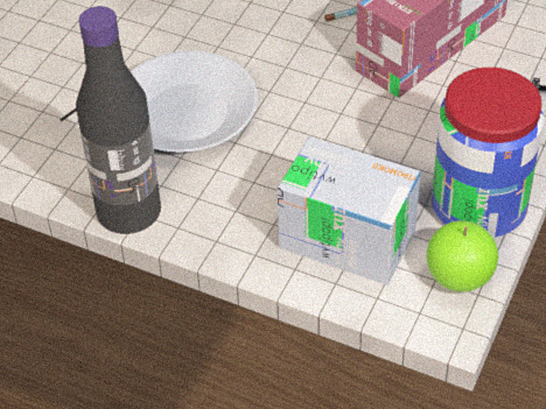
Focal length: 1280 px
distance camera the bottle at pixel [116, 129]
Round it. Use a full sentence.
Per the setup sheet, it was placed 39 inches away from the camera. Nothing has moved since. The bottle at pixel [116, 129] sits 39 inches from the camera.
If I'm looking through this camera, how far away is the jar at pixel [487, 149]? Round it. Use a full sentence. The z-distance from the camera to the jar at pixel [487, 149] is 39 inches.
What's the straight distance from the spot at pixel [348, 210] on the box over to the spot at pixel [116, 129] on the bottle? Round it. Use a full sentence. As the crow flies, the spot at pixel [348, 210] on the box to the spot at pixel [116, 129] on the bottle is 7 inches.
